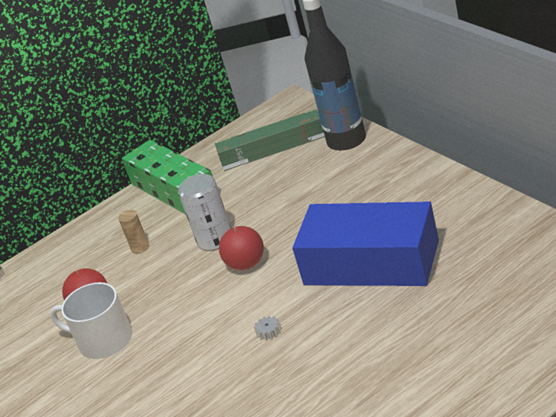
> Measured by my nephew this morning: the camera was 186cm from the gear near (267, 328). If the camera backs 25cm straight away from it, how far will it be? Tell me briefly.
That would be 211cm.
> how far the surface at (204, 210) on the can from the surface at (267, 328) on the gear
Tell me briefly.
27cm
